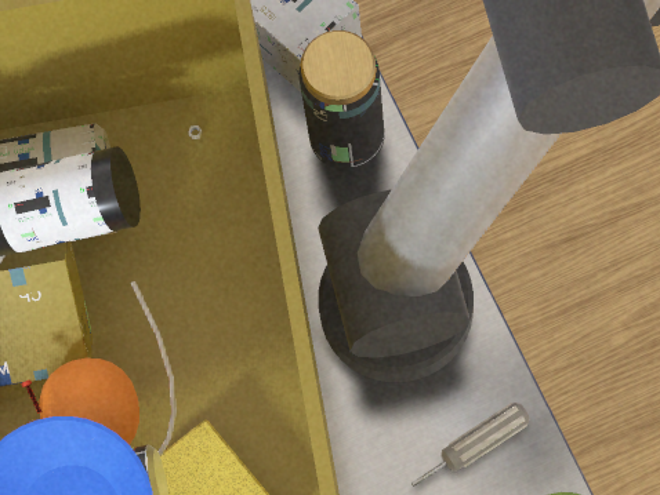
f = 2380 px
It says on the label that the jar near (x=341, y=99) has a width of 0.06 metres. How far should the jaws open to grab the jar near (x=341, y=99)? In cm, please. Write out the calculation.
Actual size = 6.0 cm (given)
No estimate is needed, so the answer is 6.0 cm.
